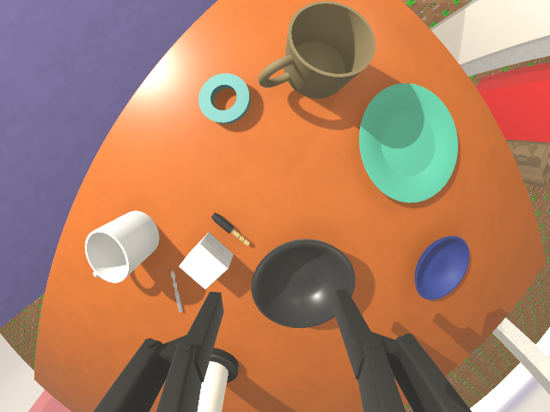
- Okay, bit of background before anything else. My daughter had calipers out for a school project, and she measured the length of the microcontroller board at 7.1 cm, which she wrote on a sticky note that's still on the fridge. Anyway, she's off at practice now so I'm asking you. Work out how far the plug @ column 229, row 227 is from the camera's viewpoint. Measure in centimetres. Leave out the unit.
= 31.4
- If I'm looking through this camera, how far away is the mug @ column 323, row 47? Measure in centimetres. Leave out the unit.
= 26.7
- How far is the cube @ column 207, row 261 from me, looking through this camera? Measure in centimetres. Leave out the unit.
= 28.7
